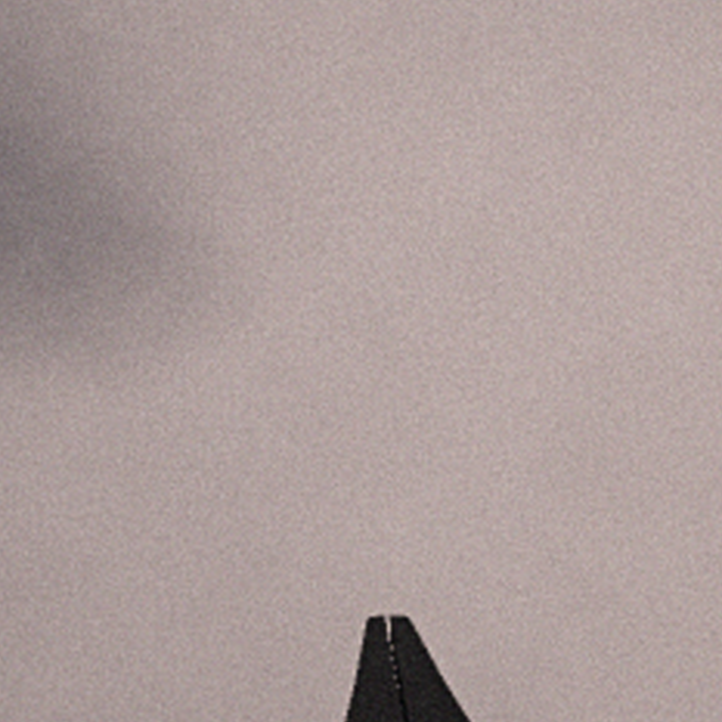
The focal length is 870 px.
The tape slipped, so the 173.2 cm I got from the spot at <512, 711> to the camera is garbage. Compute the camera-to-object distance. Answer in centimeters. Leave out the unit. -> 28.8
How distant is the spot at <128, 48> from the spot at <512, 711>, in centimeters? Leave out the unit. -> 22.5
